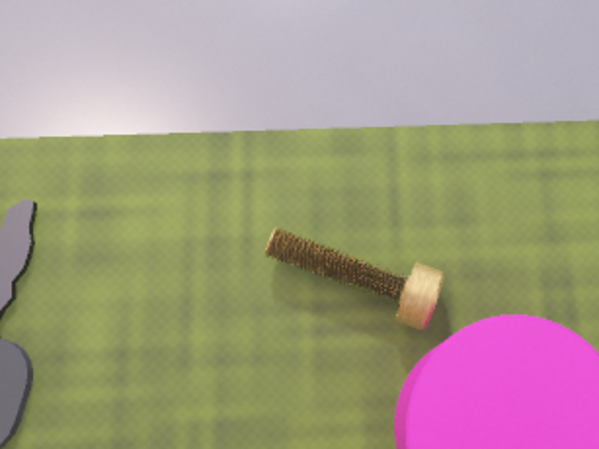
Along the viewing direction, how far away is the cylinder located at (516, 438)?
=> Roughly 14 centimeters.
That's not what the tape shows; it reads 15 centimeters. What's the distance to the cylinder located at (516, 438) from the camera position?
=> 15 centimeters.
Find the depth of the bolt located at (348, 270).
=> Roughly 20 centimeters.
